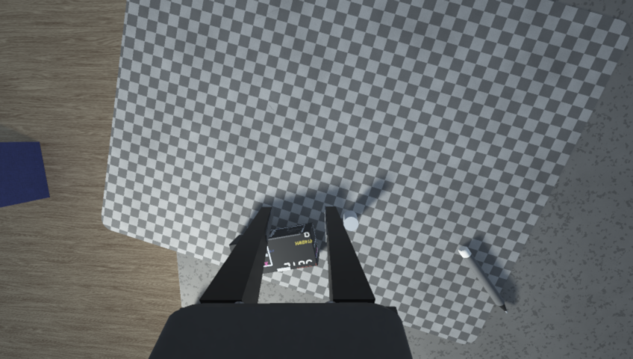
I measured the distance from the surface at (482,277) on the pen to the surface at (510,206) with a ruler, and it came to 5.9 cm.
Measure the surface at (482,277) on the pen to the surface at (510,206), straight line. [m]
0.059 meters.
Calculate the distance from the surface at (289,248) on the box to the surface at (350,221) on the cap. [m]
0.052 meters.
